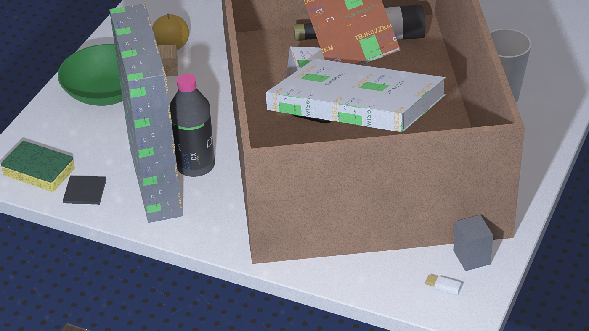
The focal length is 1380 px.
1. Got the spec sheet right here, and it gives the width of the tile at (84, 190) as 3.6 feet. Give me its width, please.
About 0.2 feet, going by the photo. Is 3.6 feet a typo?
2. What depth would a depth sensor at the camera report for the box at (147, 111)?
6.6 feet
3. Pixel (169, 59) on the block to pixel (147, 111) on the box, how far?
1.3 feet
